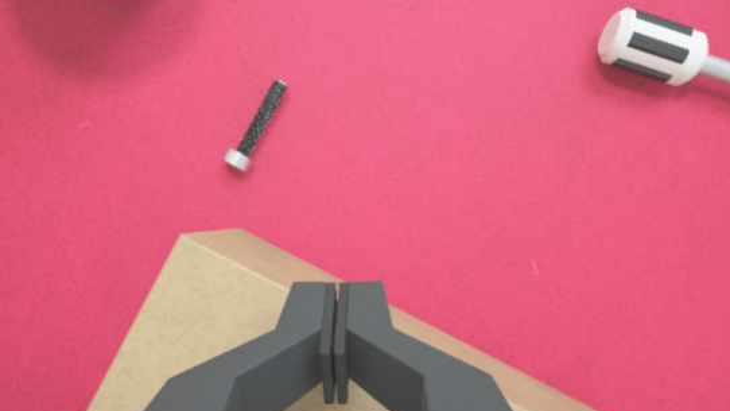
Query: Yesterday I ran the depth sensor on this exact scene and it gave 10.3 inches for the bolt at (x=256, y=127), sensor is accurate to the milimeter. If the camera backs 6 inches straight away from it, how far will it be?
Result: 16.3 inches
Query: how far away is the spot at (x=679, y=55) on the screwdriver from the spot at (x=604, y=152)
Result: 2.2 inches
